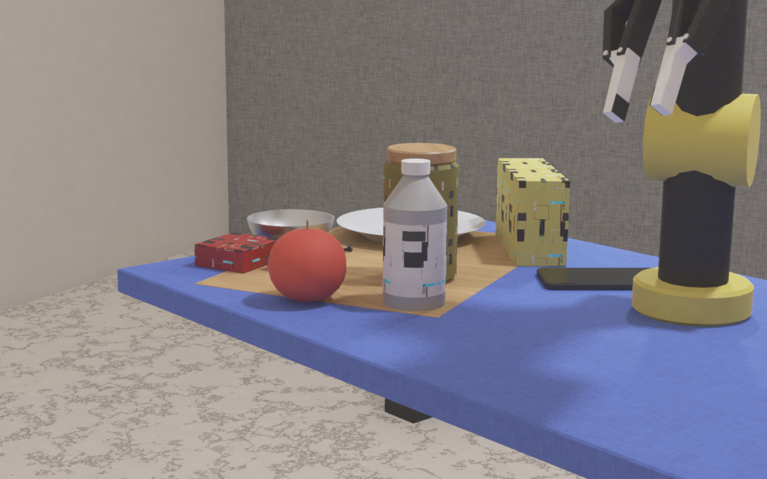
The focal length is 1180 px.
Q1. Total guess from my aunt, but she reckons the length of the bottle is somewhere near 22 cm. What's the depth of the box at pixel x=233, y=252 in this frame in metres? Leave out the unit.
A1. 1.39

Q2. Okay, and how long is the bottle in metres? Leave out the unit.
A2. 0.16

